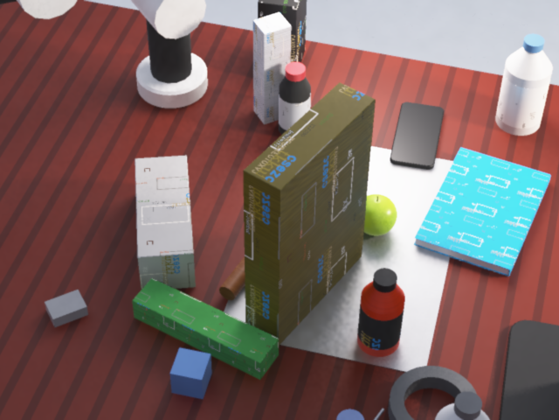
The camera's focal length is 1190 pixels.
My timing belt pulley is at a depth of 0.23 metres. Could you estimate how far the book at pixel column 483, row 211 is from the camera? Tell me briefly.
Around 1.73 metres.
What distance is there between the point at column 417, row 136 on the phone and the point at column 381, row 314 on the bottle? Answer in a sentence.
I'd say 0.43 metres.
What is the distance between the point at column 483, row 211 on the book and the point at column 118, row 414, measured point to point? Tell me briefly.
~0.6 metres
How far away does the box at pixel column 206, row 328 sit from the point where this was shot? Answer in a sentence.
The camera is 1.55 metres from the box at pixel column 206, row 328.
